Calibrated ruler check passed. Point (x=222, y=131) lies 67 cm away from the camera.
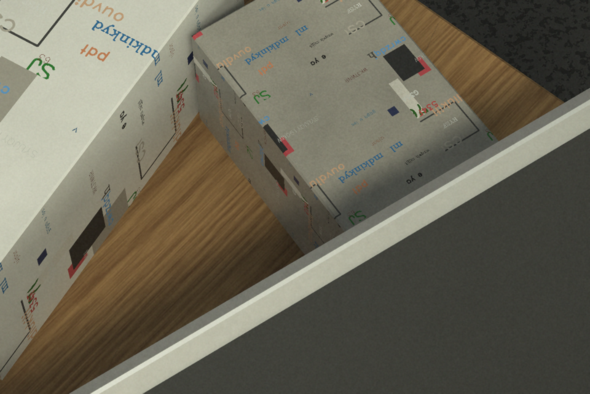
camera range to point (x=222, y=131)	67 cm.
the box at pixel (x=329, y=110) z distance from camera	62.9 cm.
